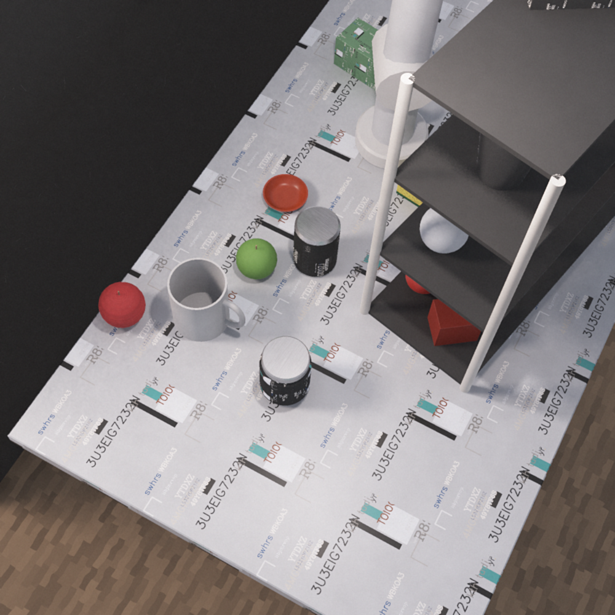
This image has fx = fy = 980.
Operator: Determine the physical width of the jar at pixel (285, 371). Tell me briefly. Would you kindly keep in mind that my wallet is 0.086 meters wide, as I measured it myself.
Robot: My estimate is 0.08 meters.
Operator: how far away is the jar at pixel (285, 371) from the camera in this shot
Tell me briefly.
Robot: It's about 1.46 meters away.
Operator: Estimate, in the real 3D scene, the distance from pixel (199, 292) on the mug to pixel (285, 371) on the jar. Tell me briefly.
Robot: Looks like 0.25 meters.
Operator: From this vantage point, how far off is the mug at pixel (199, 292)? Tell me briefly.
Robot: Roughly 1.62 meters.
